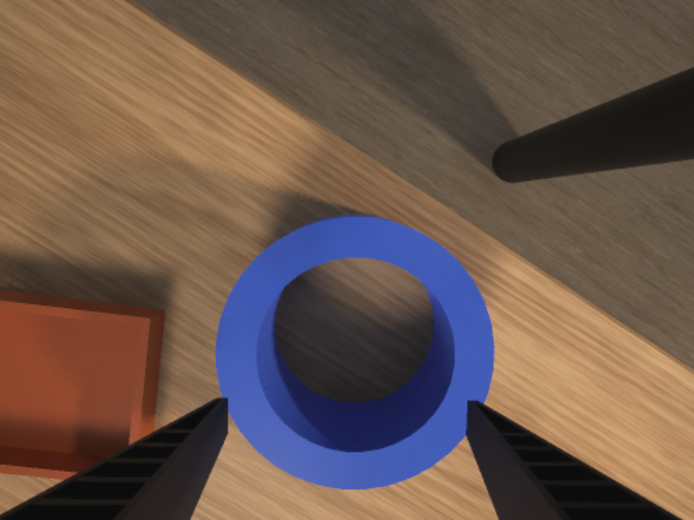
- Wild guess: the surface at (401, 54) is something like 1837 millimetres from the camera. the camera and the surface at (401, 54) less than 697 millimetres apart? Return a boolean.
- false
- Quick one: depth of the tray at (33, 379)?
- Estimated at 237 millimetres.
